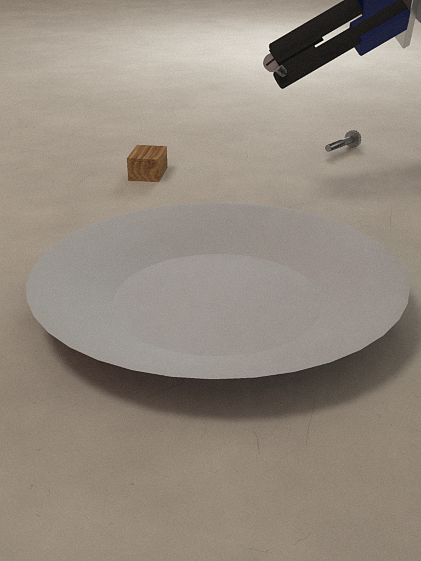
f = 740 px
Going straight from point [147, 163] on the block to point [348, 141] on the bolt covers 7 in.
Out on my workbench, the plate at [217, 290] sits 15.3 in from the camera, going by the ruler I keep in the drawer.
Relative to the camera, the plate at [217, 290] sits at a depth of 15.3 in.
